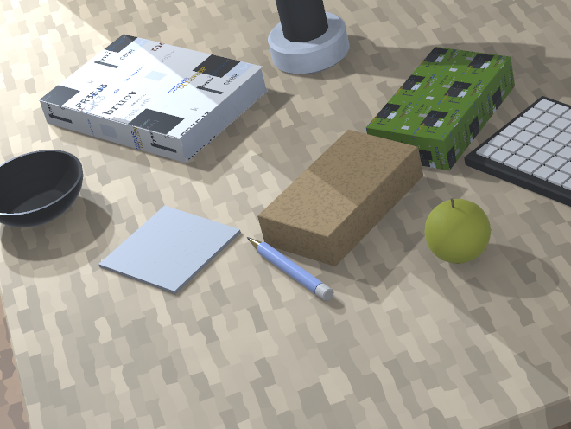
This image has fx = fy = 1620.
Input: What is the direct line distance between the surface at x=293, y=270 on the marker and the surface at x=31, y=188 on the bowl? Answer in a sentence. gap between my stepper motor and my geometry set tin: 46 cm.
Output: It's about 38 cm.
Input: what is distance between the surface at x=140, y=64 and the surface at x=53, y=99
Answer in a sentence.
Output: I'd say 11 cm.
